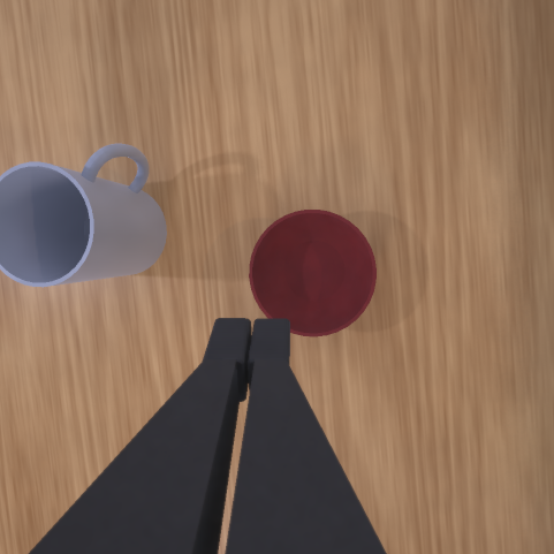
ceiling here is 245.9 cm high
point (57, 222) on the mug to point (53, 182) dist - 4.8 cm.
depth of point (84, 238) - 38.8 cm.
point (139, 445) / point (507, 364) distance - 35.7 cm.
